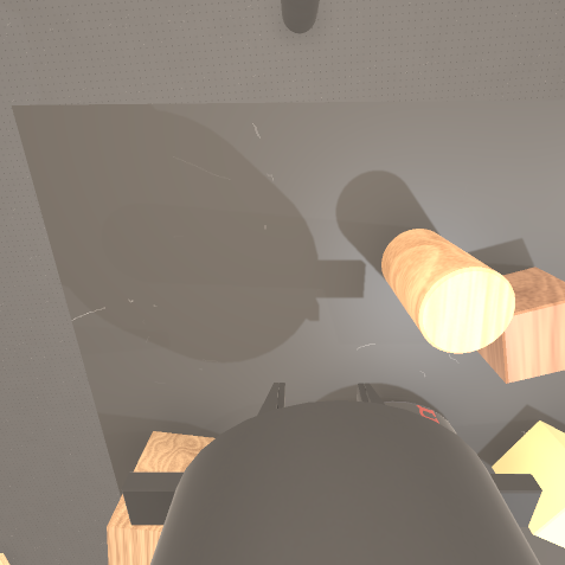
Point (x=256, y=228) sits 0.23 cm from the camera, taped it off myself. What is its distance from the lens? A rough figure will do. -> It looks closer to 16 cm, so I'd double-check that 0.23 cm.
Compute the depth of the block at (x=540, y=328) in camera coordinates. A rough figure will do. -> 14 cm
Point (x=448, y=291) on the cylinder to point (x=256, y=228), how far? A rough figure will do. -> 9 cm
